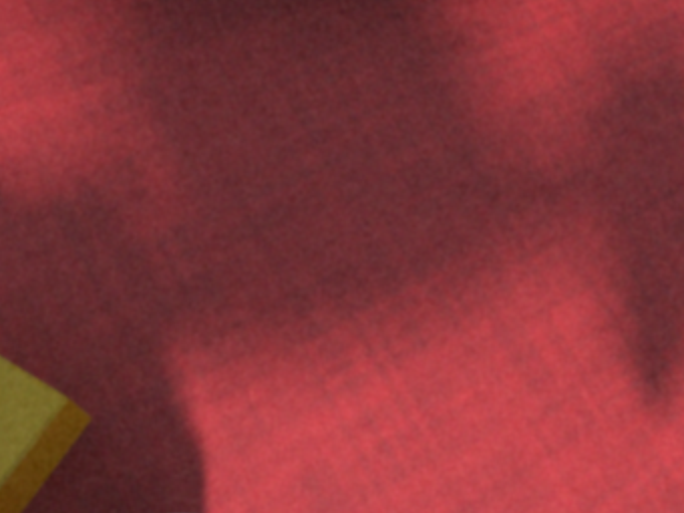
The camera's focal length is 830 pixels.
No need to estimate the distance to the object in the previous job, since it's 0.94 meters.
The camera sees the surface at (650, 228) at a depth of 0.195 meters.
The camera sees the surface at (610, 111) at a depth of 0.203 meters.
